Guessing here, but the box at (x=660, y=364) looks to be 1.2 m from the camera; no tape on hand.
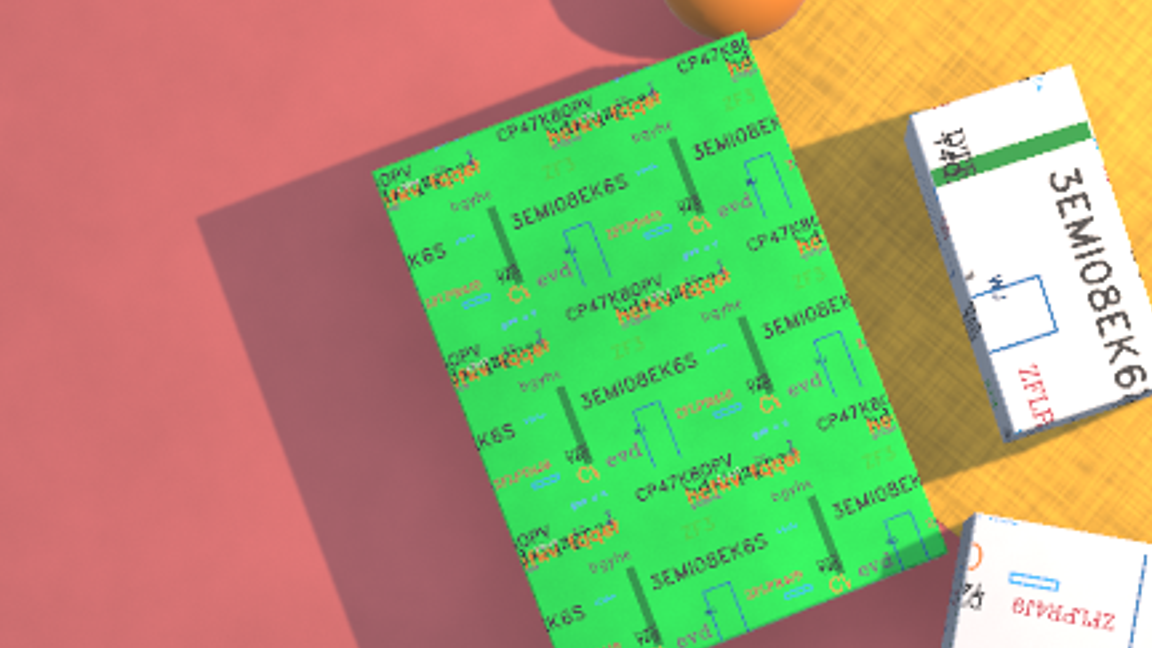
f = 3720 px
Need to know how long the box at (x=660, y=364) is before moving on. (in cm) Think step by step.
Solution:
Depth ≈ 136.6 cm
Edges: (556, 102), (761, 626)
Apparent span = √((761 − 556)² + (626 − 102)²) = 563 px
Physical span = depth × apparent span / focal length = 136.6 × 563 / 3720 = 20.7 cm
